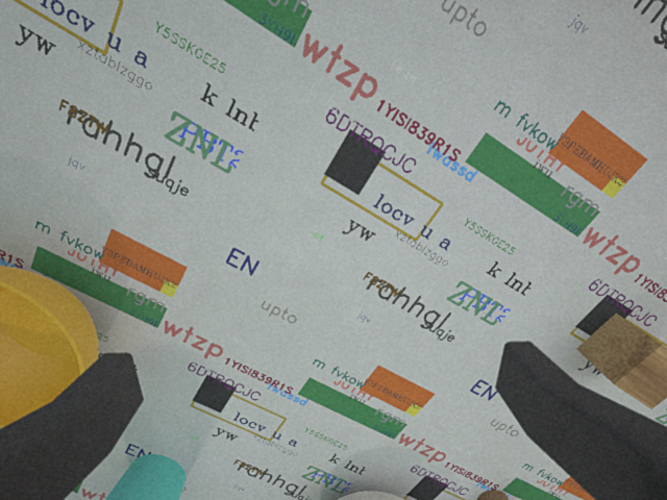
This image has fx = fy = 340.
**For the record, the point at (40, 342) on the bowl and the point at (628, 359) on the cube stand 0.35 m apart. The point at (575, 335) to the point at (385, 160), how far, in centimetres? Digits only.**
16.4

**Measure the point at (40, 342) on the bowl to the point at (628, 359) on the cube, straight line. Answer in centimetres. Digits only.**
35

